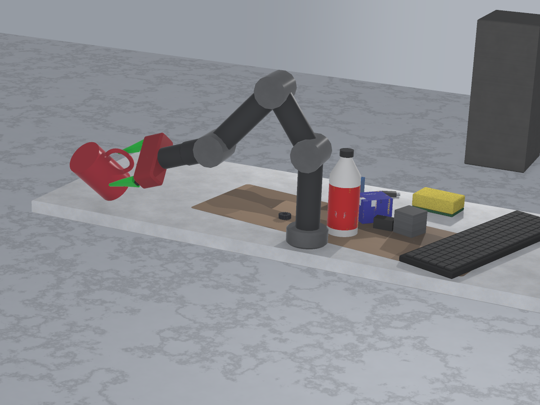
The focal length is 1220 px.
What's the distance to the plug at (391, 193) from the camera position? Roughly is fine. Looks like 2.8 m.
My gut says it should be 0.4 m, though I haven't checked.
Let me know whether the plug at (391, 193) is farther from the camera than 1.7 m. yes
